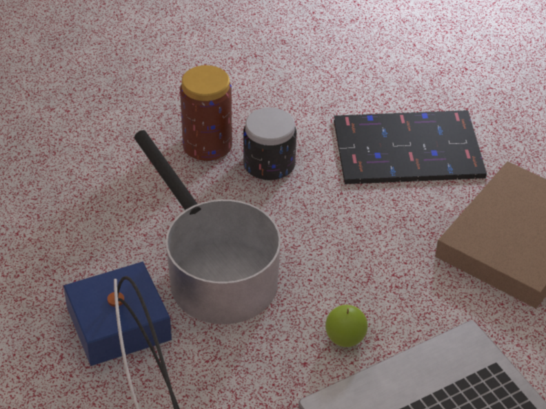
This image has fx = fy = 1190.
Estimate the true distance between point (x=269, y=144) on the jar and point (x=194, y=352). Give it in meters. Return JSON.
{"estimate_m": 0.39}
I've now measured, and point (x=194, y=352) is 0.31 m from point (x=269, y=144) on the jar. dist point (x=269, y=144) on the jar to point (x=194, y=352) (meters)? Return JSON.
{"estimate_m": 0.31}
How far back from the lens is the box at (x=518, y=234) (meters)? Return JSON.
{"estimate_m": 1.49}
